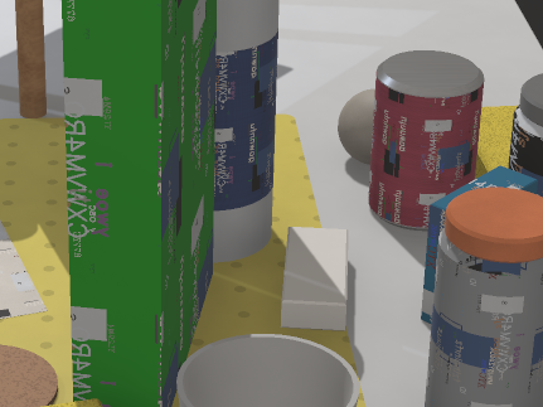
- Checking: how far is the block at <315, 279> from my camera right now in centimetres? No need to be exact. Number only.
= 113
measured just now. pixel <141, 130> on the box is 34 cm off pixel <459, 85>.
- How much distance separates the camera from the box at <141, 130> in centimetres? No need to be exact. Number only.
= 90
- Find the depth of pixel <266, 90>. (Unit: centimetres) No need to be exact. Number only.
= 113
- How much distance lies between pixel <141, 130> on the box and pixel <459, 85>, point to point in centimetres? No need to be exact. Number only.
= 34
